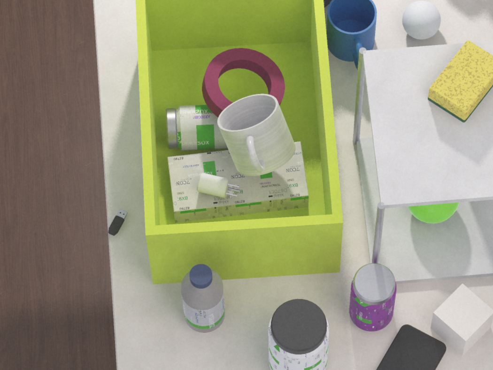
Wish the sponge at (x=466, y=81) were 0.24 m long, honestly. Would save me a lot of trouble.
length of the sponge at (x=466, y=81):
0.1 m.
